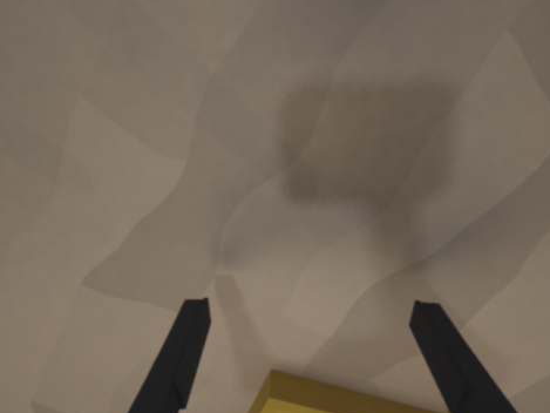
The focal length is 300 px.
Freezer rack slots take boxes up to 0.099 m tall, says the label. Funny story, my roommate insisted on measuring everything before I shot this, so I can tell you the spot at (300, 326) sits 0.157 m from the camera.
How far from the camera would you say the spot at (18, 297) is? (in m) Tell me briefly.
0.158 m from the camera.
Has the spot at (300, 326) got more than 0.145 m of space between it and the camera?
yes
